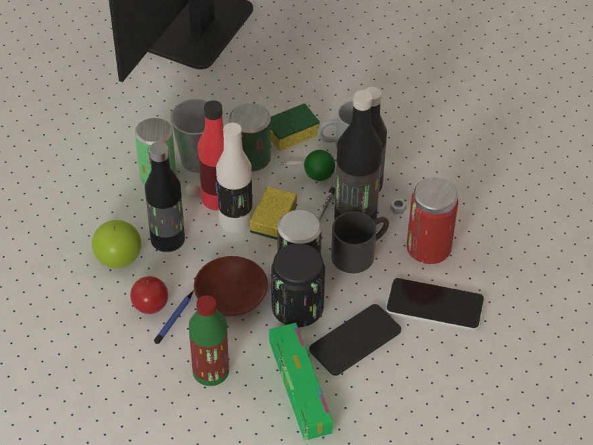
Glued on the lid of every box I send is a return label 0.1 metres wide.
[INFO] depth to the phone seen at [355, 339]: 2.3 metres.
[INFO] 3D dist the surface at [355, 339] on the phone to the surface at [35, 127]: 0.8 metres.
